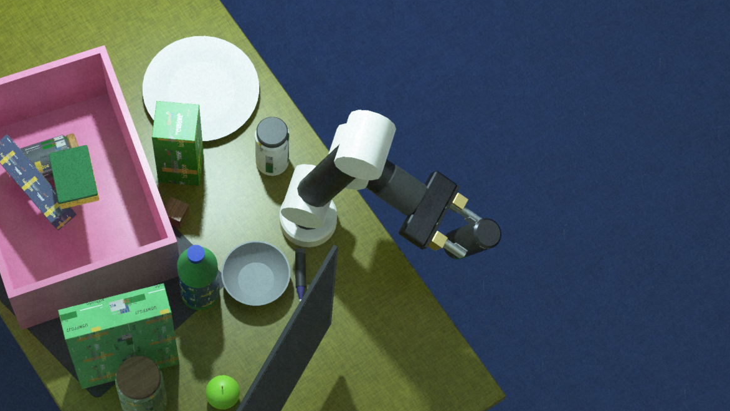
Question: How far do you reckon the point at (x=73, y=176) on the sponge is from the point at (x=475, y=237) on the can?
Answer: A string stretched from the point at (x=73, y=176) on the sponge to the point at (x=475, y=237) on the can would measure 0.71 metres.

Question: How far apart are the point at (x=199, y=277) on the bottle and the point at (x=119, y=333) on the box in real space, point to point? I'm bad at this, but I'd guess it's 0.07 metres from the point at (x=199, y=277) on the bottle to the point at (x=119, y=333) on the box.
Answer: A straight line from the point at (x=199, y=277) on the bottle to the point at (x=119, y=333) on the box would be 0.2 metres long.

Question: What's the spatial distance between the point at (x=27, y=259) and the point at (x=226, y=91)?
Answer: The 3D distance between the point at (x=27, y=259) and the point at (x=226, y=91) comes to 0.49 metres.

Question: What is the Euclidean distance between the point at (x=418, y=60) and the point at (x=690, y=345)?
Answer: Straight-line distance, the point at (x=418, y=60) to the point at (x=690, y=345): 0.88 metres.

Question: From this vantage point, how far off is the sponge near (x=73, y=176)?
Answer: The distance from the camera to the sponge near (x=73, y=176) is 3.28 metres.

